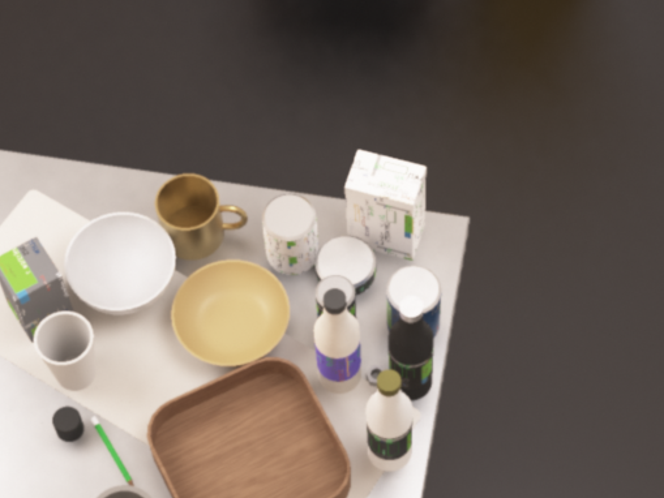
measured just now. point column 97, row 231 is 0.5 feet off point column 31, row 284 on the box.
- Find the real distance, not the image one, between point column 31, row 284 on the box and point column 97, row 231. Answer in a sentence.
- A straight line from point column 31, row 284 on the box to point column 97, row 231 would be 0.5 feet long.
